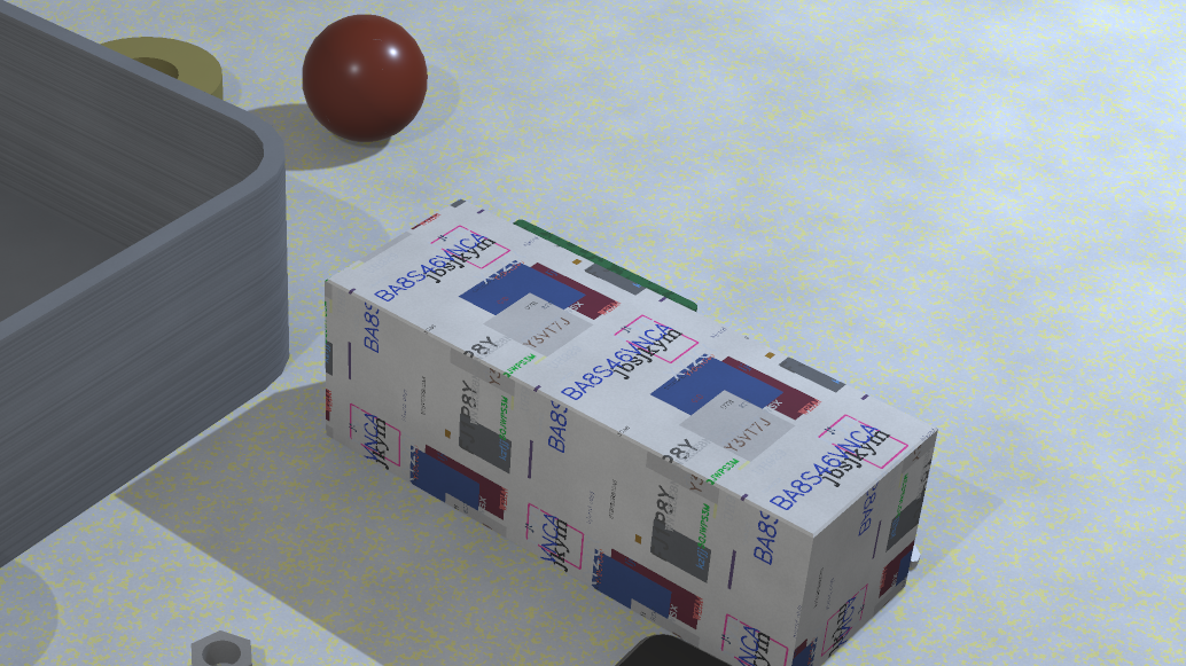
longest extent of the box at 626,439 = 0.223 m
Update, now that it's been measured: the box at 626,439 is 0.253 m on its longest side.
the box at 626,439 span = 0.253 m
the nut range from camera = 0.826 m
